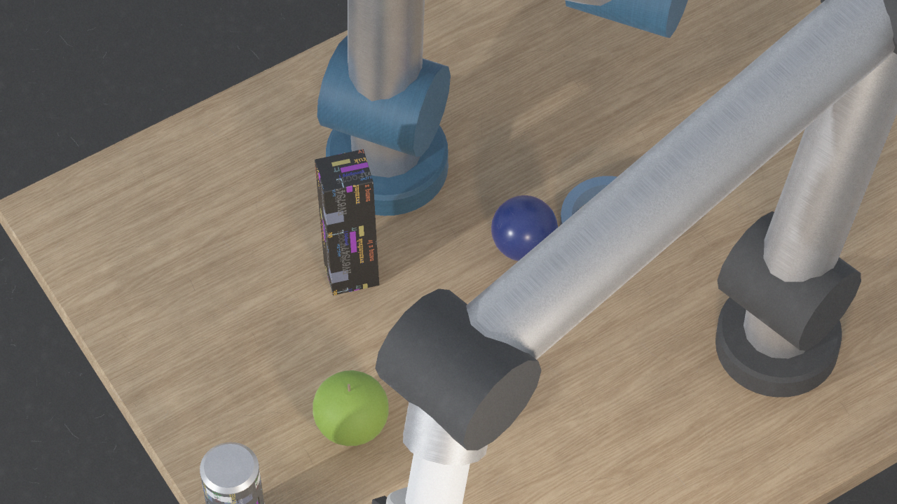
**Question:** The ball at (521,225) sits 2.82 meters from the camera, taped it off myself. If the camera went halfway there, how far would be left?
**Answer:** 1.41 meters.

